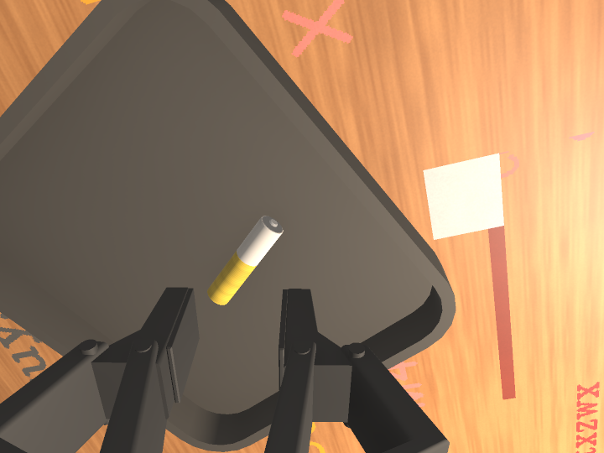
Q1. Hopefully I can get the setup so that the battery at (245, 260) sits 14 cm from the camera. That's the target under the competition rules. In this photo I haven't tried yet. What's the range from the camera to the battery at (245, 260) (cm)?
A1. 18.7 cm

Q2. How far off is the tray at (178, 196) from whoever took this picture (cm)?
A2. 18.6 cm

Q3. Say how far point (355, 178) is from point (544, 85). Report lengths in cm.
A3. 7.5 cm

